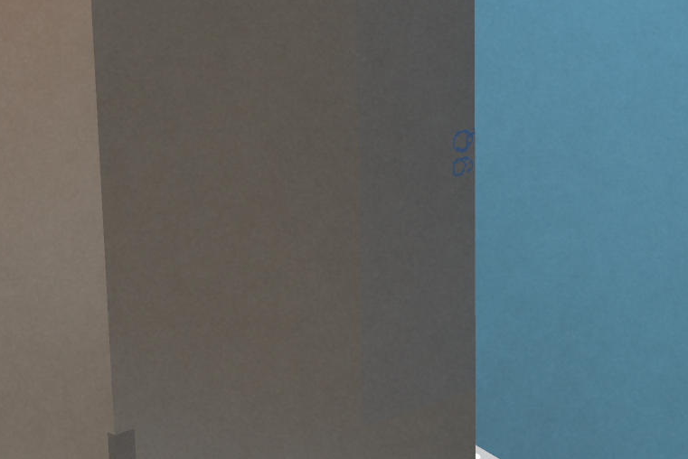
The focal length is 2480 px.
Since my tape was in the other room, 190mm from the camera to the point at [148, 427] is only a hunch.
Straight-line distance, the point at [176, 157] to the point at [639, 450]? 458mm.
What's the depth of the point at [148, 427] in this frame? 362mm.
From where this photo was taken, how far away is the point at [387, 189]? 383mm.
